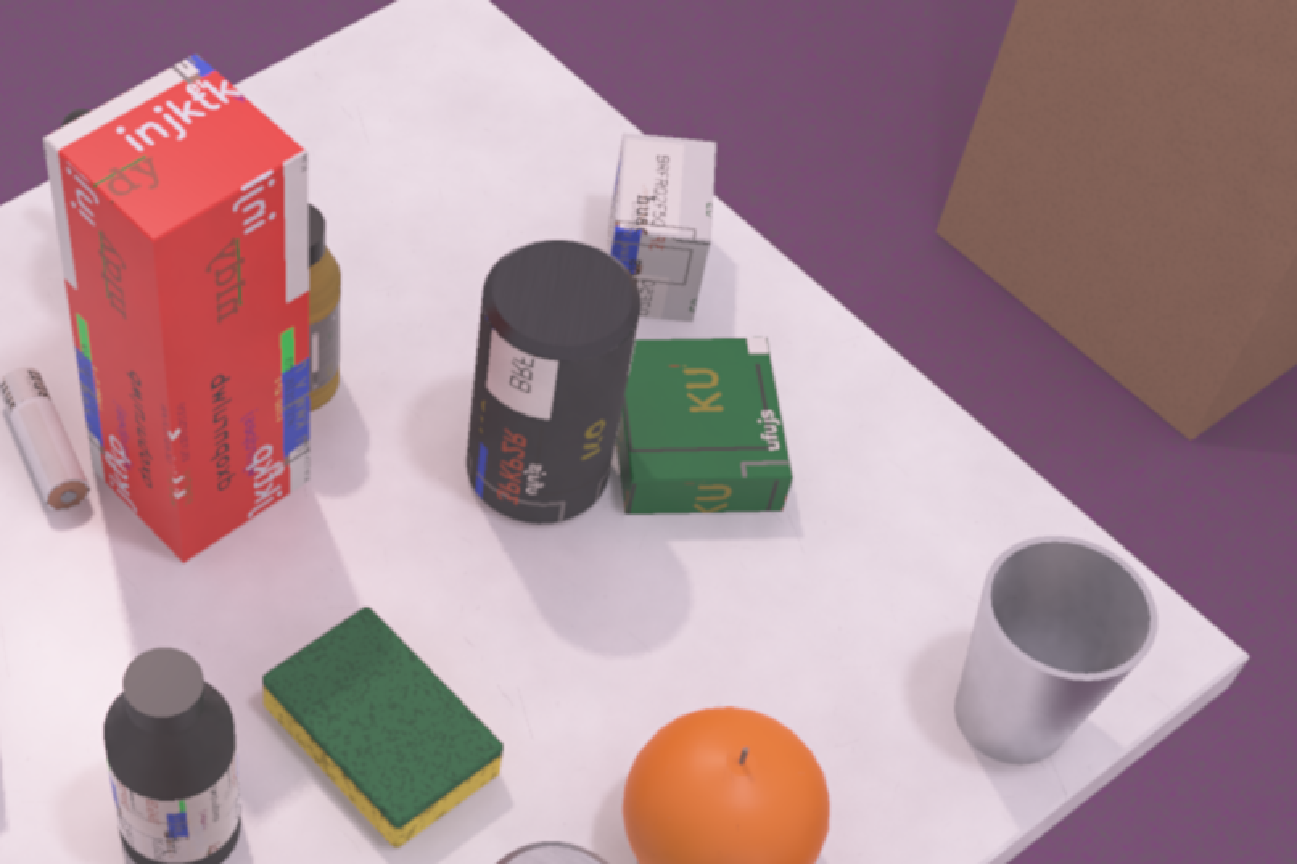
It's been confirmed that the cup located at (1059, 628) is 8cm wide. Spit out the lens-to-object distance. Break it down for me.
Real span = 8.0 cm (as stated)
Endpoints: (982, 590), (1100, 702)
Span in the image = √((1100 − 982)² + (702 − 590)²) = 163 px
Focal length ≈ 2110 px
Depth = focal length × real span ÷ span in the image = 2110 × 8.0 ÷ 163 = 103.6 cm
